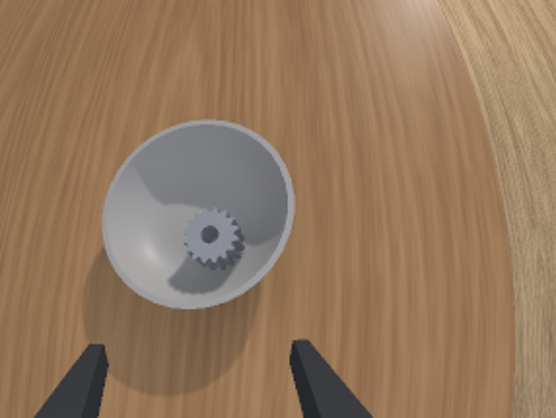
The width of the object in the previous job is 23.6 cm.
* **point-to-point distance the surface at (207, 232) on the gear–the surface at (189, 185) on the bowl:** 3.8 cm
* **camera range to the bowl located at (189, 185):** 19.8 cm
